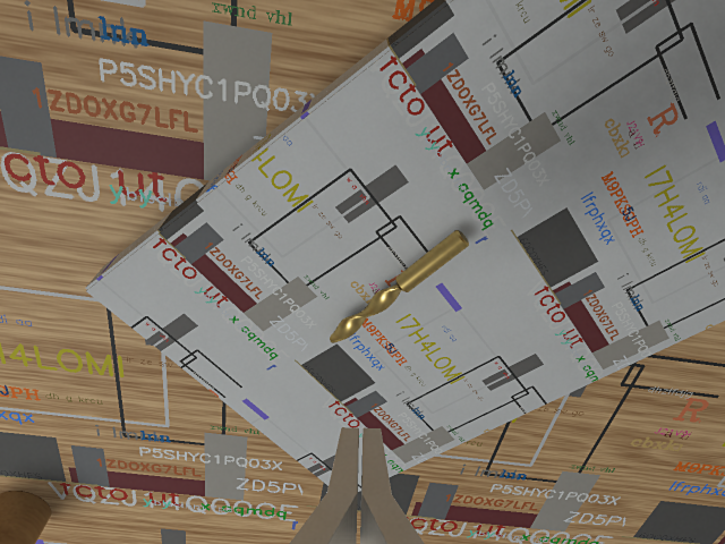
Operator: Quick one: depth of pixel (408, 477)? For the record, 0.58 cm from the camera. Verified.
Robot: About 27.4 cm, going by the photo. Is 0.58 cm a typo?
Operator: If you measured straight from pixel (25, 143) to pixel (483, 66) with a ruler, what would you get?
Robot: Straight line: 15.7 cm.
